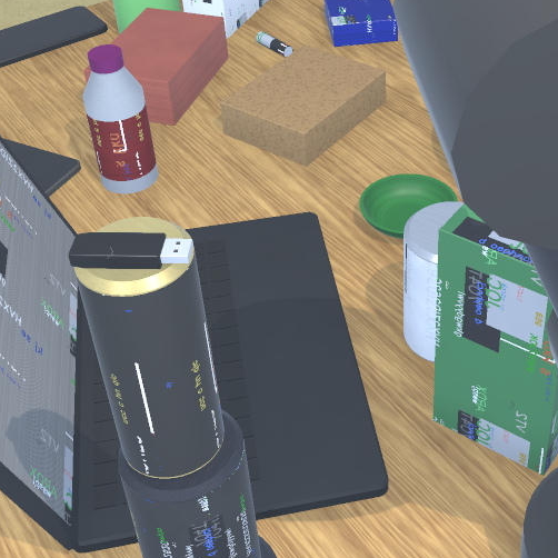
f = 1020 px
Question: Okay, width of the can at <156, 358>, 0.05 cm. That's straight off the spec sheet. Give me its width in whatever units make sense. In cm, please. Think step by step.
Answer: 0.05 cm can't be right, so I'll go by the picture.
Depth ≈ 47.9 cm
Edge pixels: (103, 375), (211, 357)
Apparent size = √((211 - 103)² + (375 - 357)²) = 109 px
Physical size = depth × apparent size / focal length = 47.9 × 109 / 1020 = 5.1 cm
